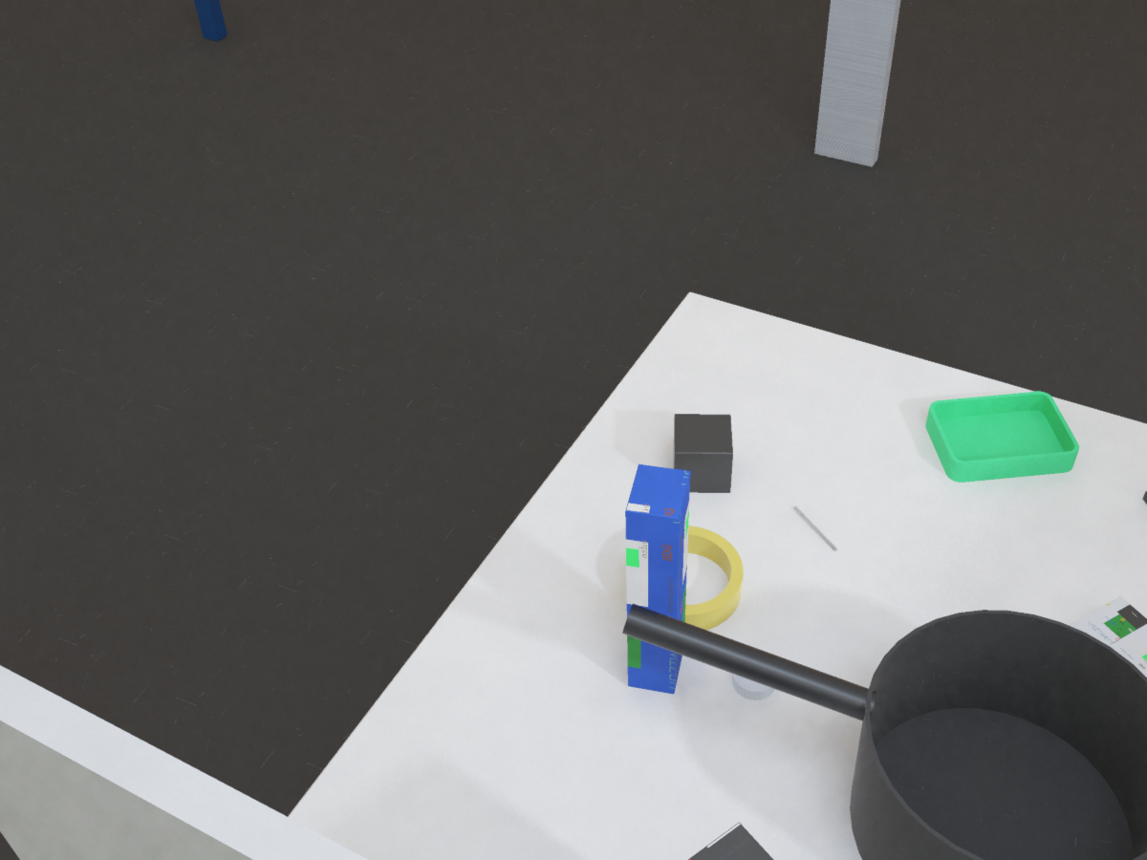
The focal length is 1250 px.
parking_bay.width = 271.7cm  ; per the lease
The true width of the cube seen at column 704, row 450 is 5.1cm.
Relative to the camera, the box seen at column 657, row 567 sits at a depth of 87.1cm.
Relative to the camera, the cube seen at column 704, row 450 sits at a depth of 109.3cm.
